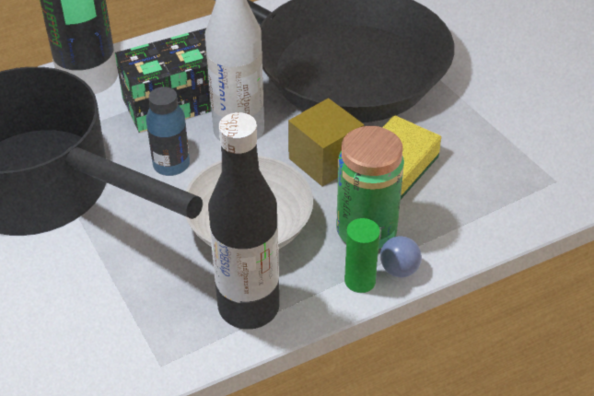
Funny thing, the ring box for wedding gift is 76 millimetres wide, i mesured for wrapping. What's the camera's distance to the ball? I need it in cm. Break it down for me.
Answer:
Real size ≈ 3.8 cm
Opposite edges: (380, 256), (421, 256)
Apparent size = 421 − 380 = 41 px
Focal length ≈ 930 px
Distance from the camera = focal length × real size ÷ apparent size = 930 × 3.8 ÷ 41 = 86.2 cm
